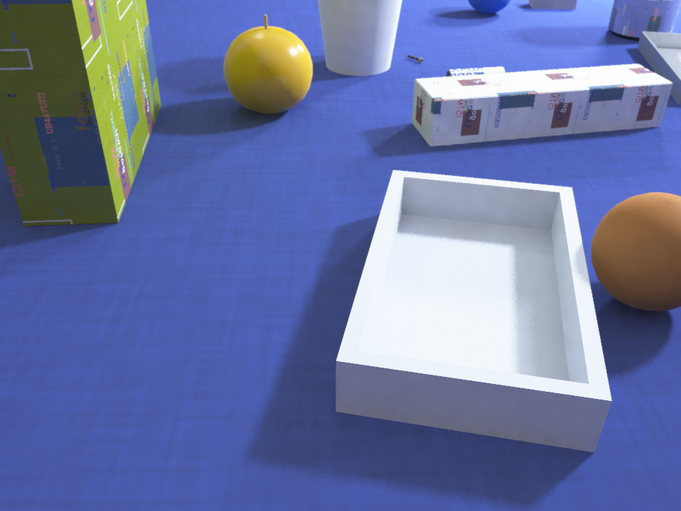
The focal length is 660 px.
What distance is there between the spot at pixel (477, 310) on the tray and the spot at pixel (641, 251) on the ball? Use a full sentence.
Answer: As the crow flies, the spot at pixel (477, 310) on the tray to the spot at pixel (641, 251) on the ball is 3.1 inches.
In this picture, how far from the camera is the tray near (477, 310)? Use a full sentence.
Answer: The depth of the tray near (477, 310) is 12.6 inches.
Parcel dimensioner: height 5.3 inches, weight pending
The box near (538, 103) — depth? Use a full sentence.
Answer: The range from the camera to the box near (538, 103) is 18.9 inches.
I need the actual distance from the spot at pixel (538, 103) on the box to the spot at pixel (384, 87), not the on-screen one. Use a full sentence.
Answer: The straight-line distance between the spot at pixel (538, 103) on the box and the spot at pixel (384, 87) is 6 inches.
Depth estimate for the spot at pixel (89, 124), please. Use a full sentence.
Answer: The camera sees the spot at pixel (89, 124) at a depth of 14 inches.
